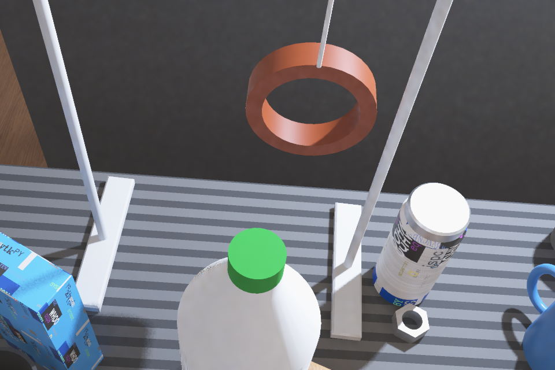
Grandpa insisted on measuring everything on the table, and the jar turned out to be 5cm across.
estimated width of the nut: 3cm
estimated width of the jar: 5cm
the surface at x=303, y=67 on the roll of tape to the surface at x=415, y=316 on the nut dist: 27cm
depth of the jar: 47cm
